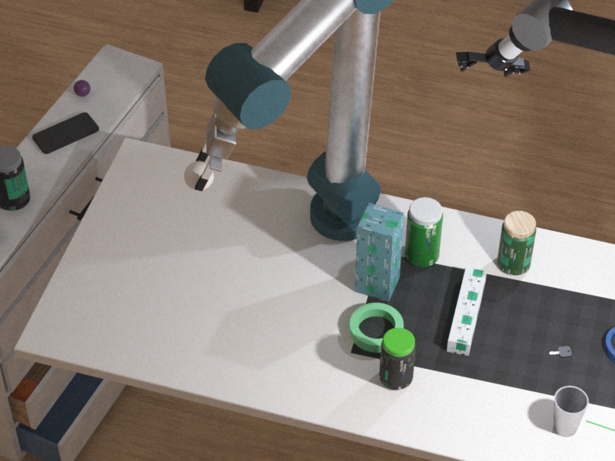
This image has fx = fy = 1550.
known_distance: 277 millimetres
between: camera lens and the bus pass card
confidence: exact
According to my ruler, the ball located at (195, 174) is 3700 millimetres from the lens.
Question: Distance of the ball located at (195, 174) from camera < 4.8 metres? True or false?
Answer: true

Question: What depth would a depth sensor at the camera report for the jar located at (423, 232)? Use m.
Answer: The jar located at (423, 232) has a depth from the camera of 3.98 metres.

